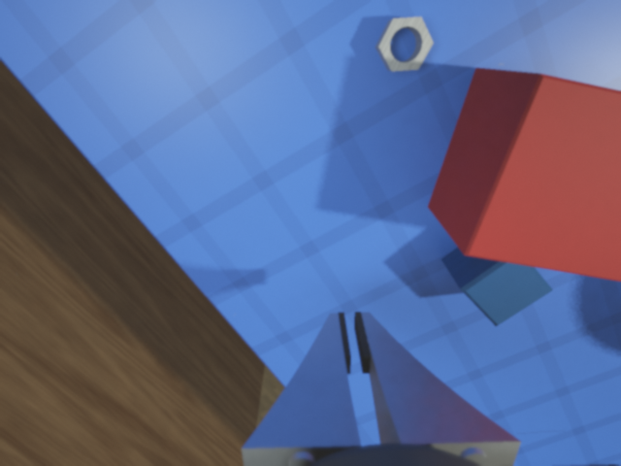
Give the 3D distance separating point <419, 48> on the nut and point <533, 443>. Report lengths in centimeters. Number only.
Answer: 23.8
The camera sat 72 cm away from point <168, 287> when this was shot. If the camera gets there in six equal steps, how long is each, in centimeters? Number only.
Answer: 12
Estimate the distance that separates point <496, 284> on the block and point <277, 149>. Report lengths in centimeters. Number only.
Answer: 10.2
